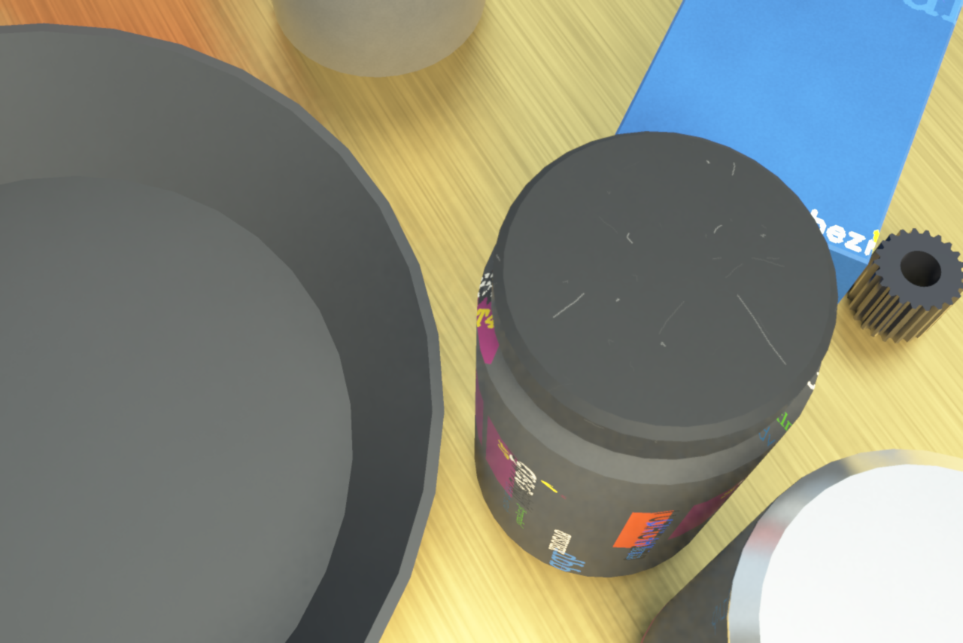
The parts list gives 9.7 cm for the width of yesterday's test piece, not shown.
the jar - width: 6.7 cm
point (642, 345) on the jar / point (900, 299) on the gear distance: 14.4 cm
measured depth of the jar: 19 cm
